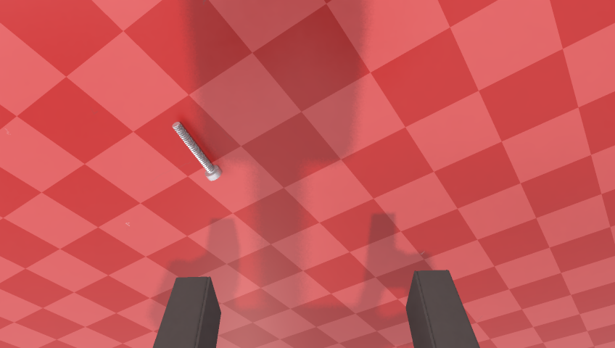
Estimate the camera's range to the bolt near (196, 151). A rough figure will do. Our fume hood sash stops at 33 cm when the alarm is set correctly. 15 cm
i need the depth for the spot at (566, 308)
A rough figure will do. 24 cm
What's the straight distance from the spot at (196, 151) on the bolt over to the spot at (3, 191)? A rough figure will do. 8 cm
